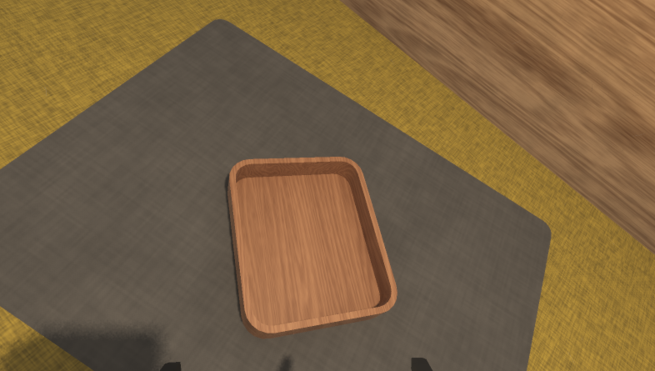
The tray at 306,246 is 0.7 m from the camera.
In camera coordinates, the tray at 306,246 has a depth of 0.7 m.
